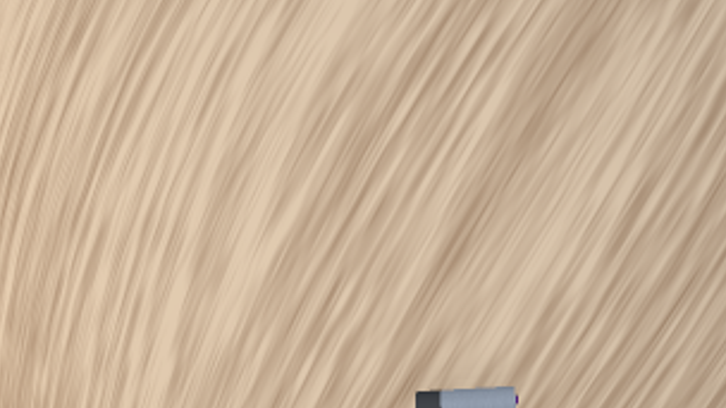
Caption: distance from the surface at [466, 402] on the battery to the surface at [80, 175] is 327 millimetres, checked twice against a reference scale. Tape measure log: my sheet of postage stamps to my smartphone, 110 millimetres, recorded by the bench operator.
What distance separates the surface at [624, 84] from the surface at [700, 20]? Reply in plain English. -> In the real scene, the surface at [624, 84] and the surface at [700, 20] are separated by 68 millimetres, point to point.
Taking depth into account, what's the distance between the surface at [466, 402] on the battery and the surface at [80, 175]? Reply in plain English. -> Measured in 3D, the distance from the surface at [466, 402] on the battery to the surface at [80, 175] is 327 millimetres.
